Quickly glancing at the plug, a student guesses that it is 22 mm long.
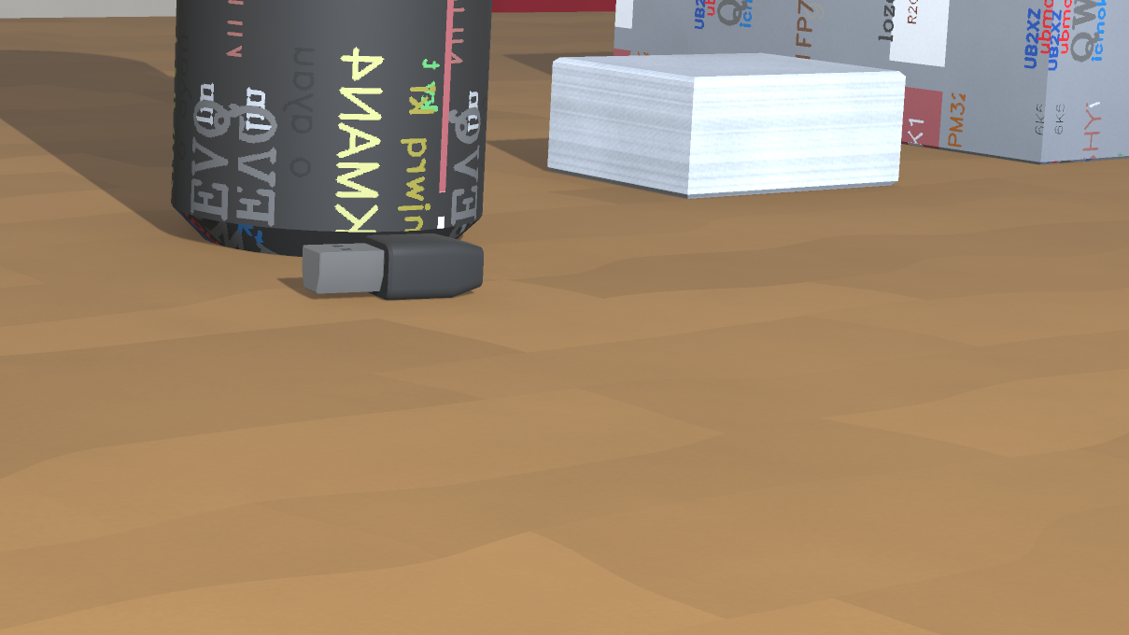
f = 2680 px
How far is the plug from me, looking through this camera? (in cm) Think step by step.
Physical size: about 3.2 cm
Edges: (302, 269), (483, 264)
Apparent size = sqrt((483 - 302)^2 + (269 - 264)^2) = 181 px
Depth = focal length * physical size / apparent size = 2680 * 3.2 / 181 = 47.4 cm
